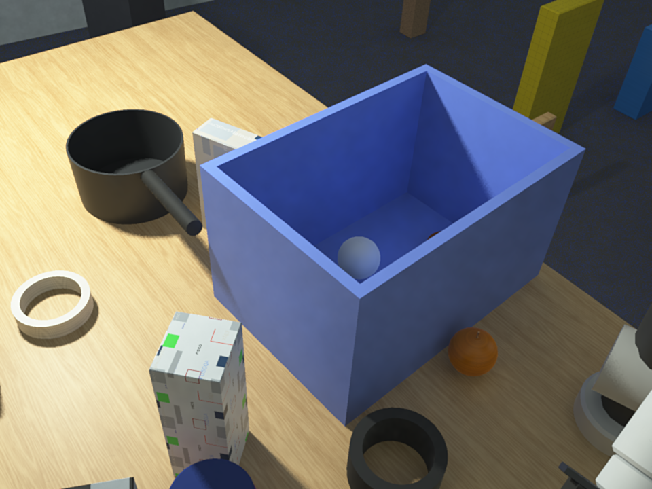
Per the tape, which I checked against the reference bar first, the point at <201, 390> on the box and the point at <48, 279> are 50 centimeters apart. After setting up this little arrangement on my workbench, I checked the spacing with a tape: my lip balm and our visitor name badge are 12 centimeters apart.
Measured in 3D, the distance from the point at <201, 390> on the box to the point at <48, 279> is 50 centimeters.
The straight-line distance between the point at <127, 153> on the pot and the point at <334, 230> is 47 centimeters.
